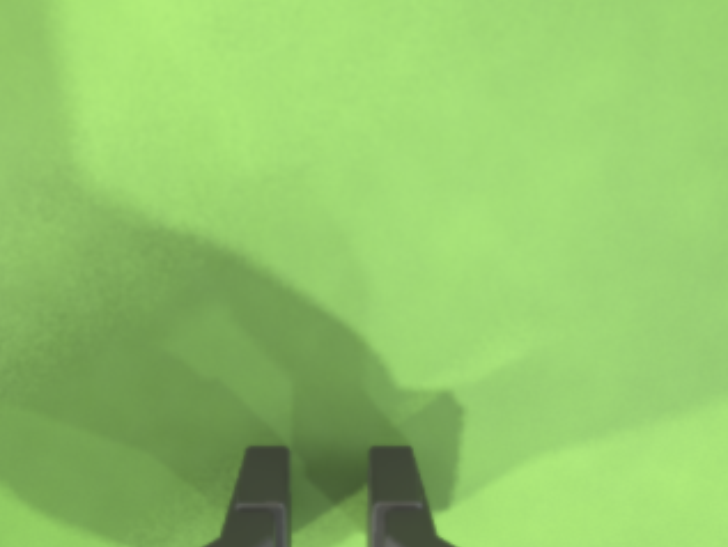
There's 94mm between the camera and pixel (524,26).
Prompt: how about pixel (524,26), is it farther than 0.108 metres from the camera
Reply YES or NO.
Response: NO

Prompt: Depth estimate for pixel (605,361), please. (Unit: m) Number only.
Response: 0.117

